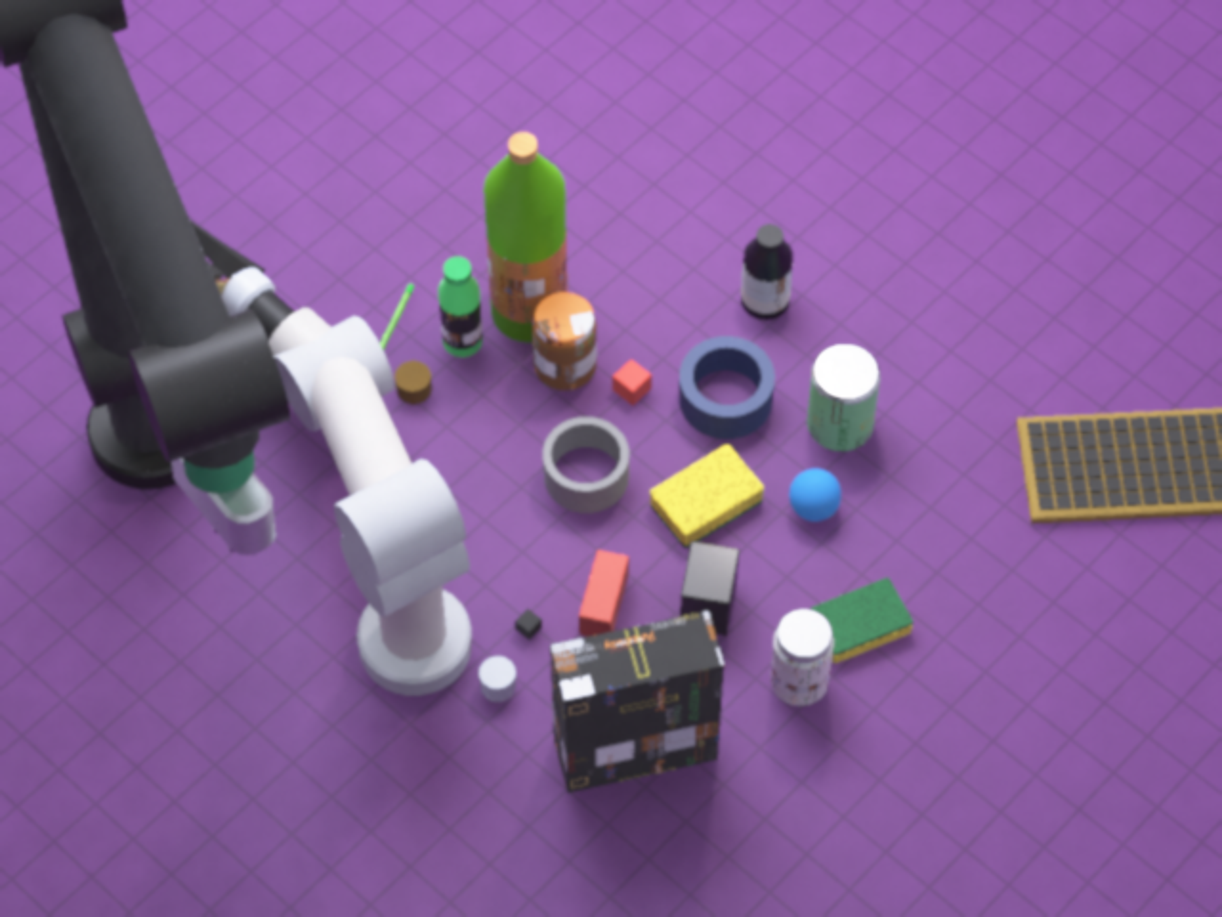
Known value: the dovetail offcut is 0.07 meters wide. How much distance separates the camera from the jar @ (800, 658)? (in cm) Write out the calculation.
Actual size ≈ 5.7 cm
Edges: (774, 654), (829, 660)
Apparent size = sqrt((829 - 774)^2 + (660 - 654)^2) = 55 px
Focal length ≈ 3090 px
Depth = focal length * actual size / apparent size = 3090 * 5.7 / 55 = 320.2 cm
